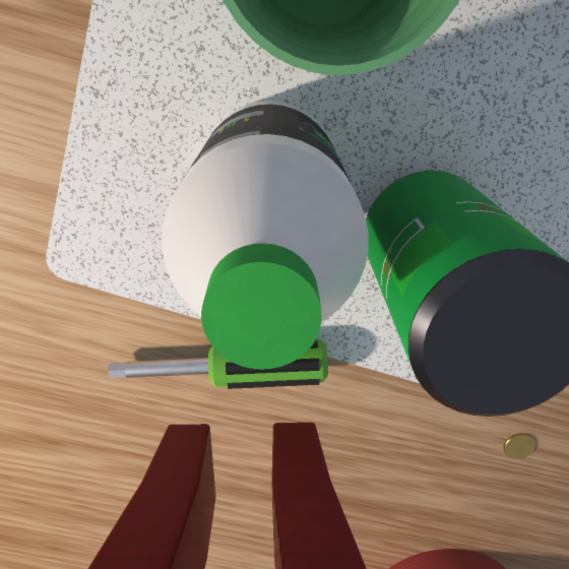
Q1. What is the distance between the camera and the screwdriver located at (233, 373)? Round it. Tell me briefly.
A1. Somewhere near 31cm.

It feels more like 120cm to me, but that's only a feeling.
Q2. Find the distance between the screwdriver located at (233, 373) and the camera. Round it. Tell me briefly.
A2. 31cm, roughly.

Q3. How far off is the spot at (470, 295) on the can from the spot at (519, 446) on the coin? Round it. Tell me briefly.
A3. About 22cm.

